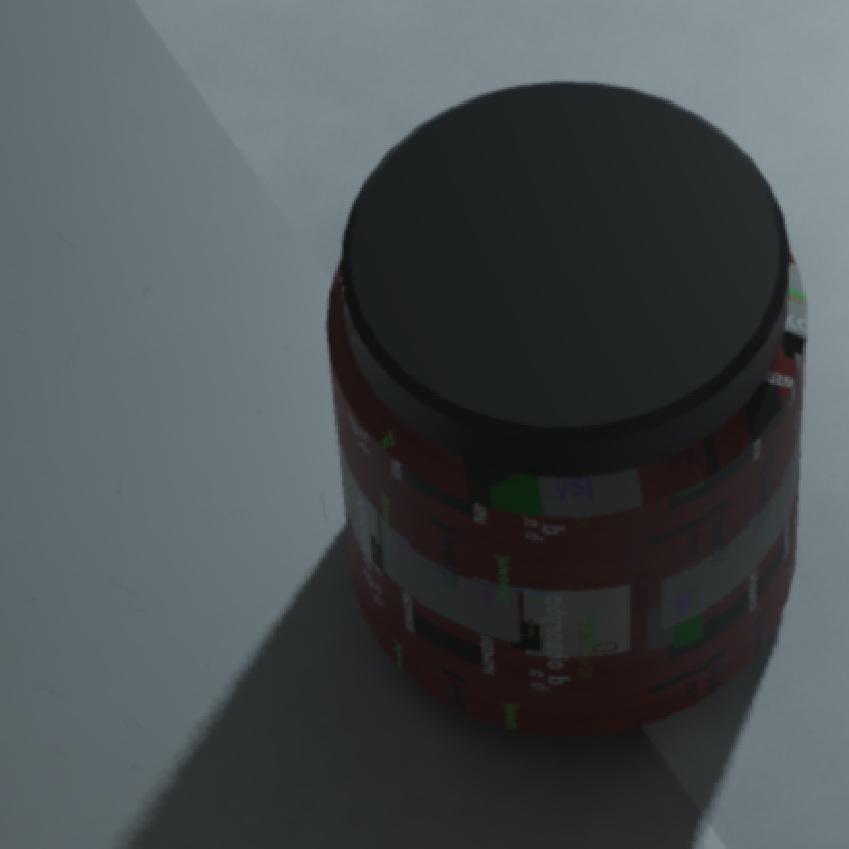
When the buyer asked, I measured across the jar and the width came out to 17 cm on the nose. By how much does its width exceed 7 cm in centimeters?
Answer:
10 cm
